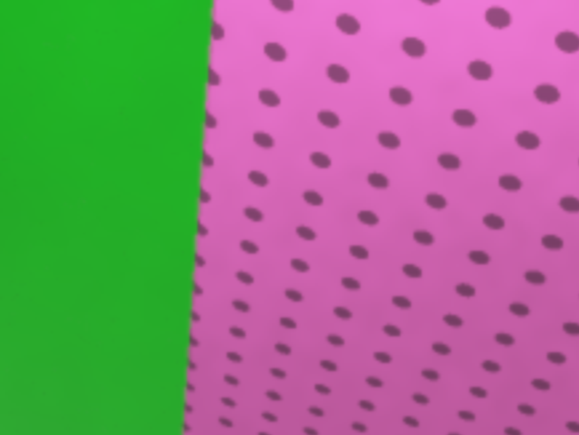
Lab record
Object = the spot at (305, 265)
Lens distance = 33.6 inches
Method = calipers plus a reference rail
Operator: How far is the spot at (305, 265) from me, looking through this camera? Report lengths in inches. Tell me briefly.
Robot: Depth: 33.6 inches.
